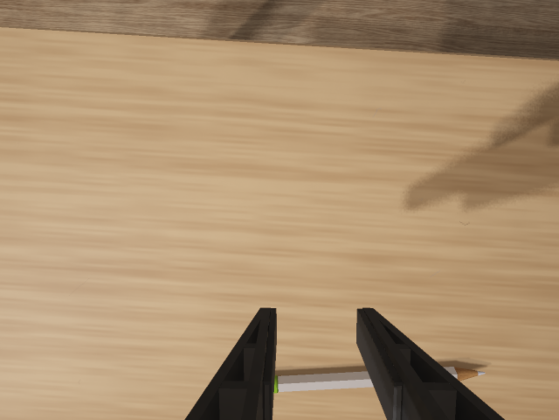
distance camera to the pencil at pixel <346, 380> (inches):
8.7
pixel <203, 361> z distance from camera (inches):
9.1
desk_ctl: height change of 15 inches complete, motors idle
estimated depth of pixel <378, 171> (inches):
8.7
